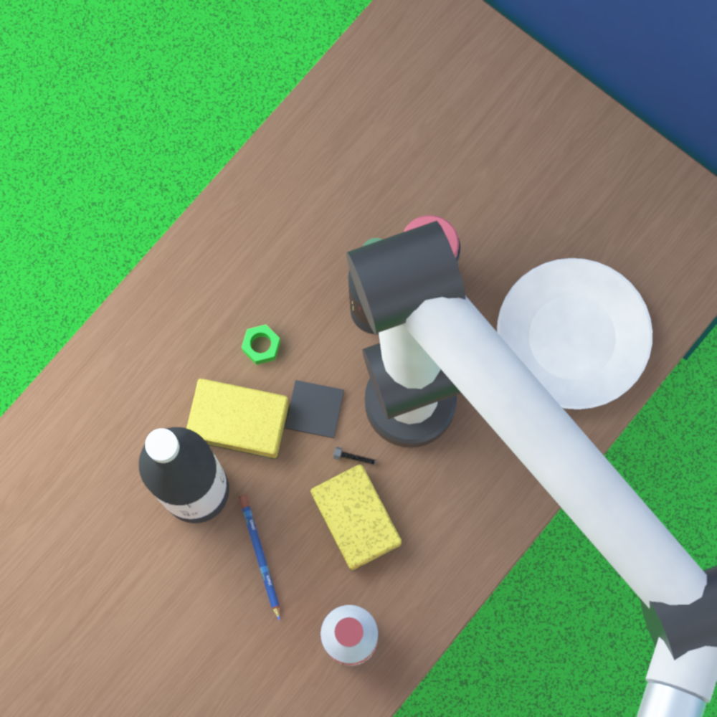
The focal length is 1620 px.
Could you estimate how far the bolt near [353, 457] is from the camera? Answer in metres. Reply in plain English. The distance between the lens and the bolt near [353, 457] is 1.82 metres.
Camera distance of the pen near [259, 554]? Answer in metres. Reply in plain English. The range from the camera to the pen near [259, 554] is 1.8 metres.
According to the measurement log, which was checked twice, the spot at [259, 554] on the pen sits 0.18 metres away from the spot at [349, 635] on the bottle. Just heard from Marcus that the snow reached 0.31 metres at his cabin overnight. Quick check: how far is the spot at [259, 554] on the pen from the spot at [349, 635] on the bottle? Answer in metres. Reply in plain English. Going straight from the spot at [259, 554] on the pen to the spot at [349, 635] on the bottle covers 0.18 metres.
